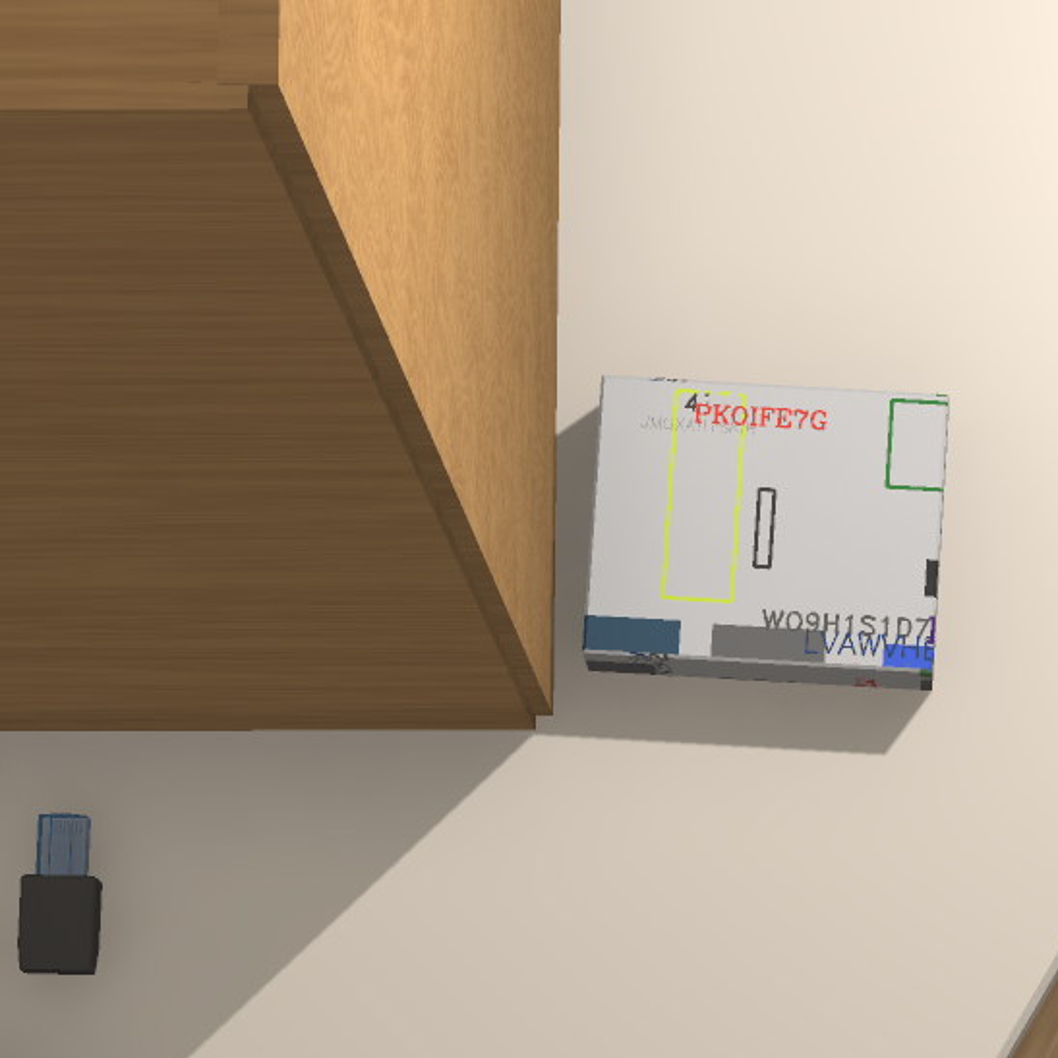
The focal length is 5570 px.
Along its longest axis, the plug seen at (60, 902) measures 0.04 metres.
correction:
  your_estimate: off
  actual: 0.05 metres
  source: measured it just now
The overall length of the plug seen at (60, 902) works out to 0.05 metres.
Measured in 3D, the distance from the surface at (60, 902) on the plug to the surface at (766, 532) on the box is 0.24 metres.
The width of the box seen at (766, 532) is 0.11 metres.
